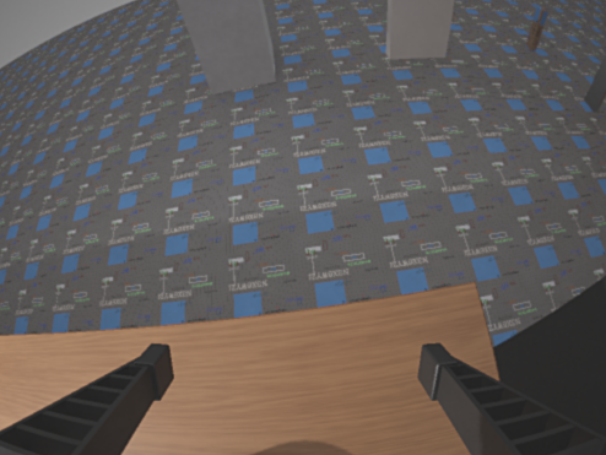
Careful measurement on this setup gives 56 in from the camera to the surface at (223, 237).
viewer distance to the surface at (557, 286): 44.8 in
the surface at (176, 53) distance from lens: 91.7 in
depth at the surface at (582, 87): 68.9 in
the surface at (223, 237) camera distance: 56 in
